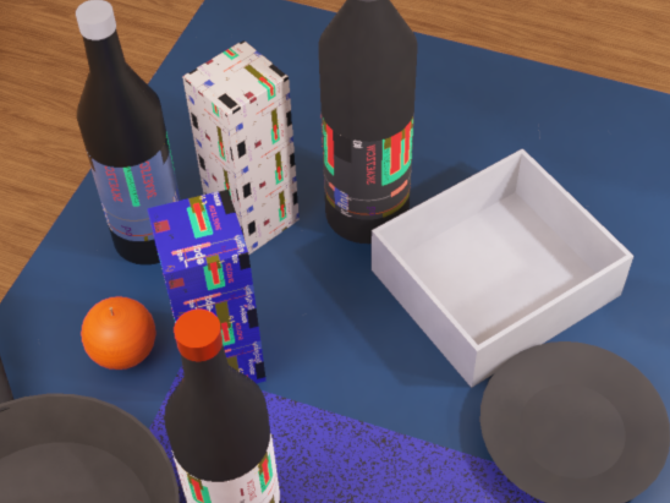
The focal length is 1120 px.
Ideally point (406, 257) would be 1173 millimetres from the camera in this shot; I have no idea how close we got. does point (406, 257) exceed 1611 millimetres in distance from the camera no
